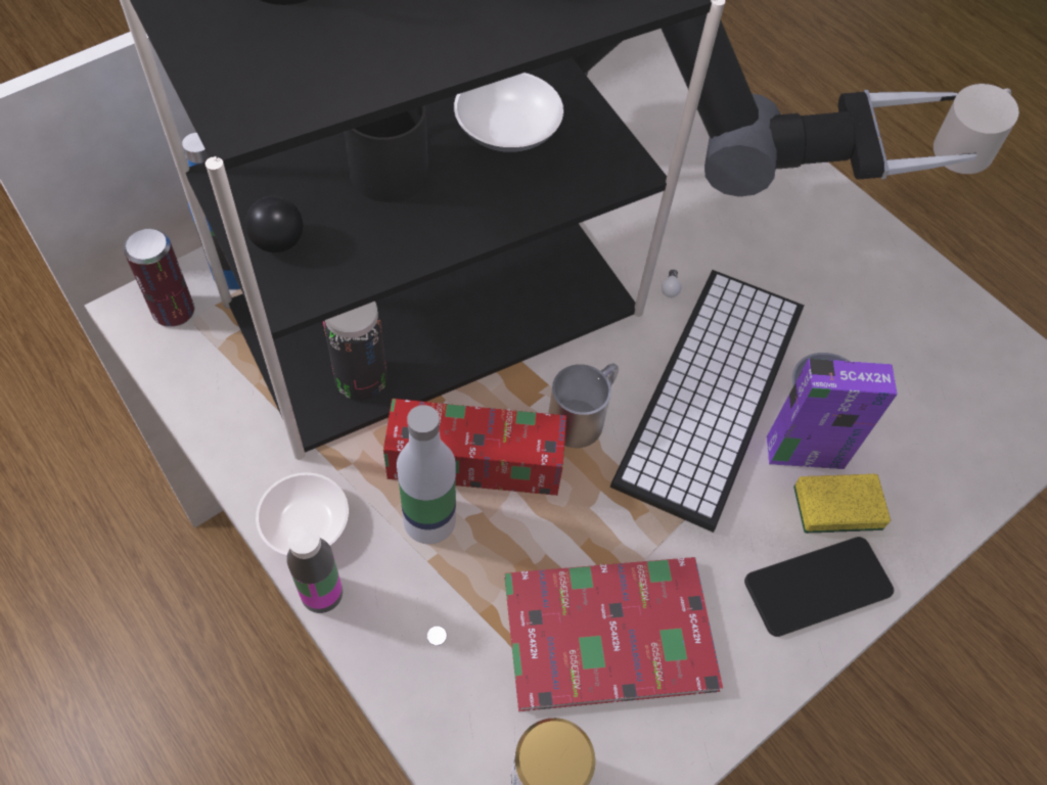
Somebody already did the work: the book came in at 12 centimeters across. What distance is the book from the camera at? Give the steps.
Actual span = 12.0 cm (given)
Edge pixels: (606, 565), (620, 701)
Span in the image = √((620 − 606)² + (701 − 565)²) = 137 px
Focal length ≈ 1000 px
Distance from the camera = focal length × actual span / span in the image = 1000 × 12.0 / 137 = 87.6 cm
